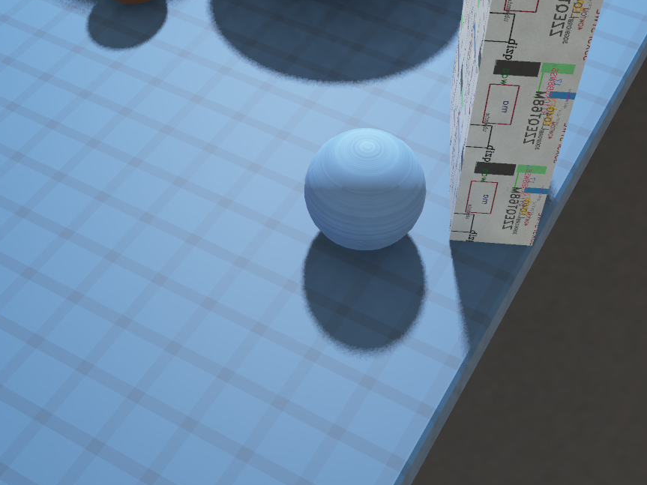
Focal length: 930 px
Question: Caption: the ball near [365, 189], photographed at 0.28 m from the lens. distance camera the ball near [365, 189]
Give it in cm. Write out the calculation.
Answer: Depth = 28.0 cm, as given
So the depth is 28.0 cm.
